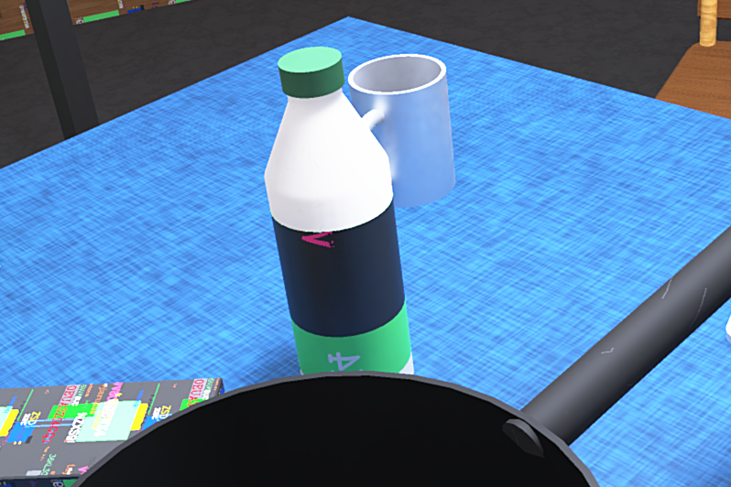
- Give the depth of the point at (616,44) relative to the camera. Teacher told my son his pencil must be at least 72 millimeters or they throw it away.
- 3279 millimeters
